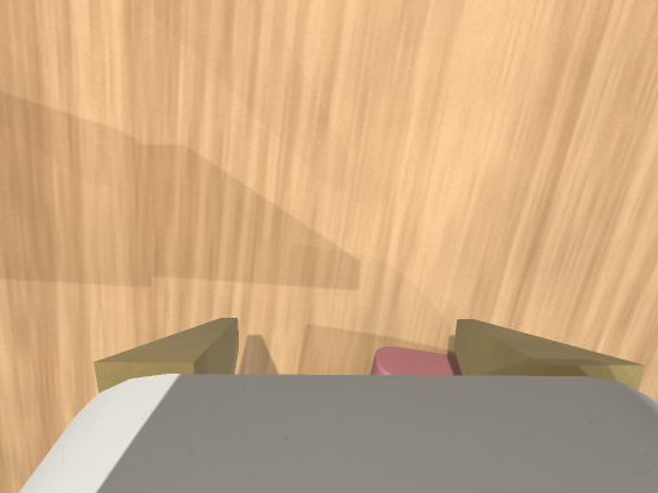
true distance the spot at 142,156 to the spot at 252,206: 34 mm
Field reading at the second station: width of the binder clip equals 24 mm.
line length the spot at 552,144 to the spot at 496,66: 27 mm
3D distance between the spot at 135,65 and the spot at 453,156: 91 mm
